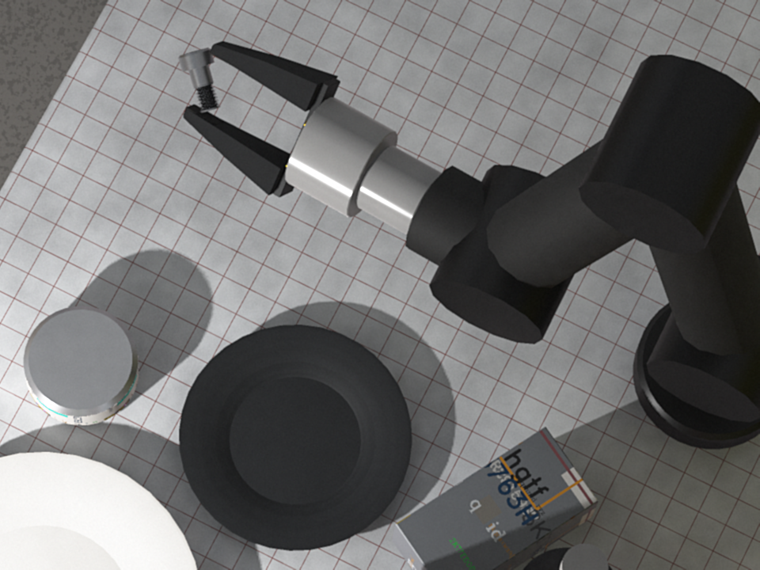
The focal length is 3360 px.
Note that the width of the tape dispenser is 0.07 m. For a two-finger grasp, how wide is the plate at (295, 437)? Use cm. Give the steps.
Depth ~ 248.8 cm
Edges: (179, 437), (411, 437)
Apparent size = 411 - 179 = 232 px
Actual size = depth * apparent size / focal length = 248.8 * 232 / 3360 = 17.2 cm
